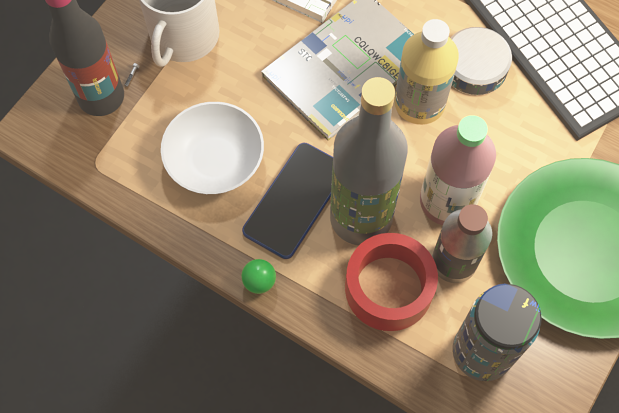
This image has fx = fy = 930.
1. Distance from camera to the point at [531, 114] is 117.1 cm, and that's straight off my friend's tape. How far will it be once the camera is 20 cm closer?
97.1 cm
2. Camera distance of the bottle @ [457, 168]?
~98.4 cm
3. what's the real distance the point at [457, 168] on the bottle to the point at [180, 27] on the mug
~38.9 cm
